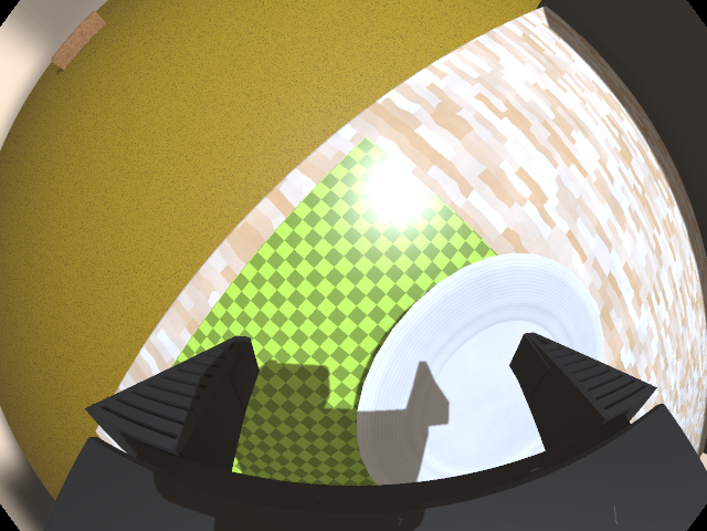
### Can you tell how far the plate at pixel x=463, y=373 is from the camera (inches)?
The plate at pixel x=463, y=373 has a depth from the camera of 6.5in.

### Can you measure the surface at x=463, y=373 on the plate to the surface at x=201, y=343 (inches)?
Measured point to point, the surface at x=463, y=373 on the plate and the surface at x=201, y=343 are 7.6in apart.

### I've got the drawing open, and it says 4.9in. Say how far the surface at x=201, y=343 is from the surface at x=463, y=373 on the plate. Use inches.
The distance from the surface at x=463, y=373 on the plate to the surface at x=201, y=343 is 4.9in.

